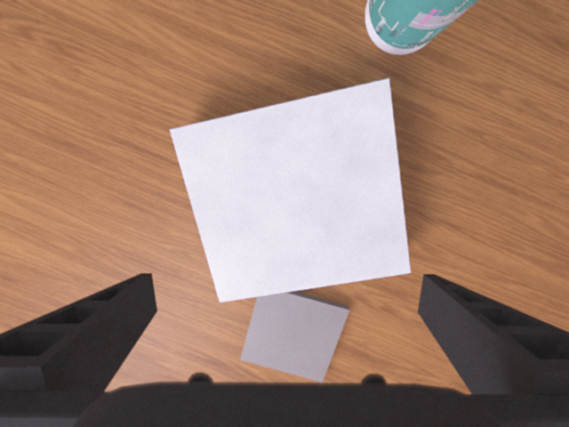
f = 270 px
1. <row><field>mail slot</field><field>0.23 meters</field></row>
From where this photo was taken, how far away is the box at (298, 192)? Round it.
0.25 meters
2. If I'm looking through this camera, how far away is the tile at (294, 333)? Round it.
0.32 meters
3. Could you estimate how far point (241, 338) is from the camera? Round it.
0.33 meters
